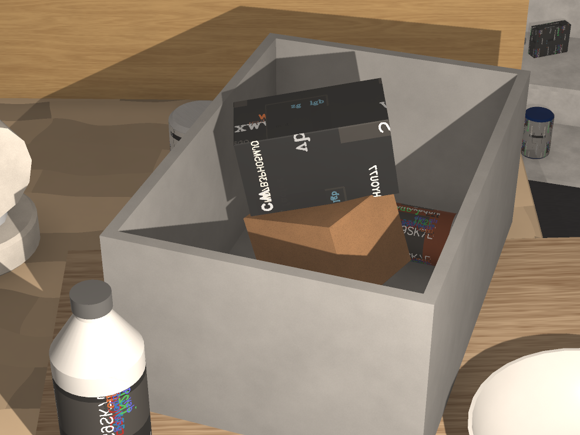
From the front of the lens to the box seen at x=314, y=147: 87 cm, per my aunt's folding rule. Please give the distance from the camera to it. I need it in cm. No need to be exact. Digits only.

87

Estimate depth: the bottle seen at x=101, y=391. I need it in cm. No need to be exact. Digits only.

74

